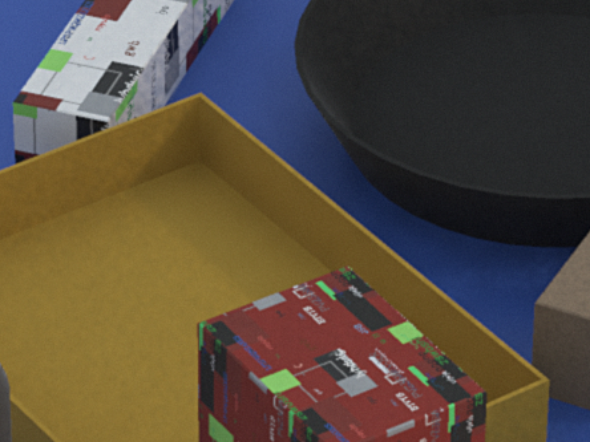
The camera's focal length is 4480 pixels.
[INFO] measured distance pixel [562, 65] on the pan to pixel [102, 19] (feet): 0.7
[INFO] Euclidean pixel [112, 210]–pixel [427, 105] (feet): 0.6
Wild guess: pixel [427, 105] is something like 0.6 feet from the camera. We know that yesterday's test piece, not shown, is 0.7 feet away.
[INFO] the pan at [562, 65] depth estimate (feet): 7.1
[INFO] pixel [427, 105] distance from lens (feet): 7
